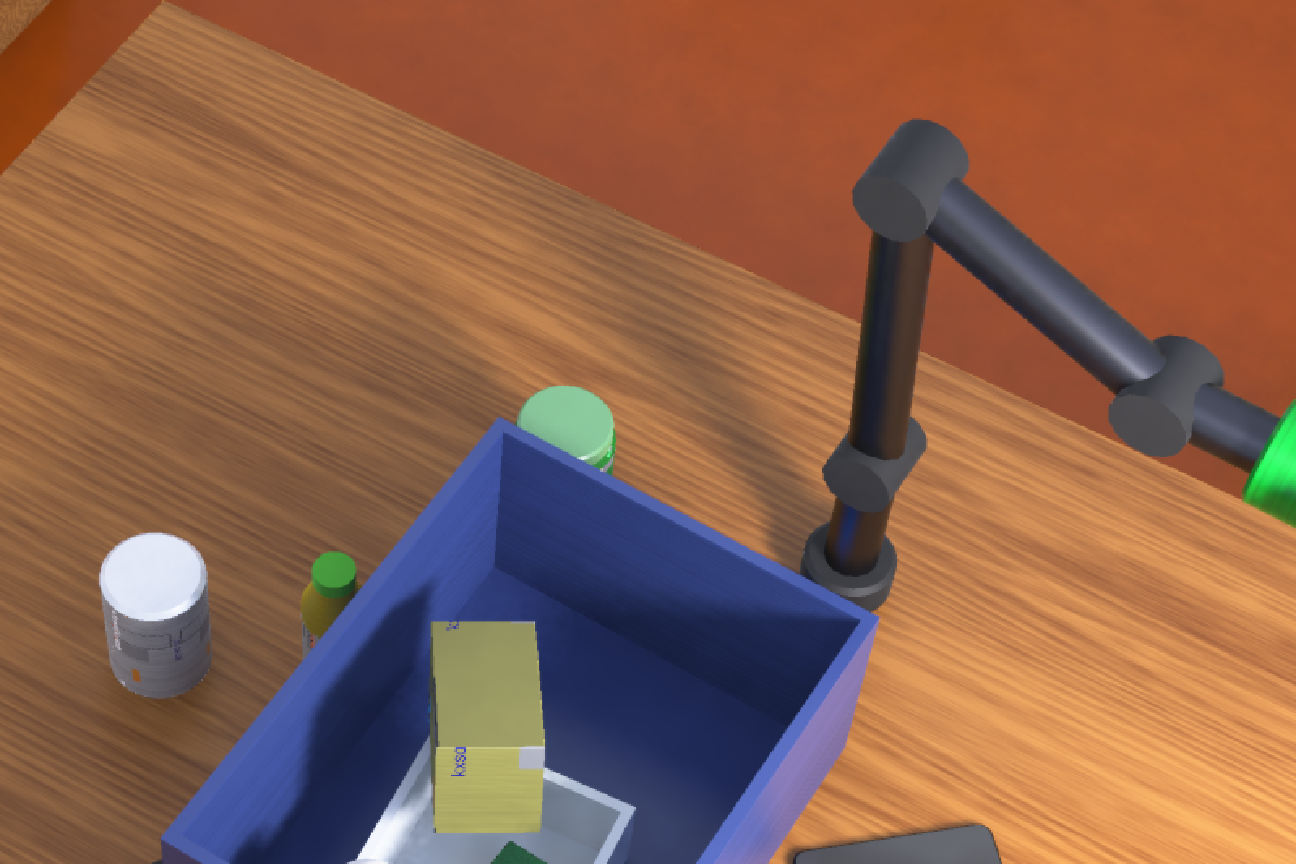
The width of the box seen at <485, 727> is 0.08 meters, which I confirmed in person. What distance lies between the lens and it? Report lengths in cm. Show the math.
True size = 8.0 cm (as stated)
Edge pixels: (430, 727), (542, 727)
Size in the image = 542 − 430 = 112 px
Focal length ≈ 2940 px
Depth = focal length × true size / size in the image = 2940 × 8.0 / 112 = 210.0 cm
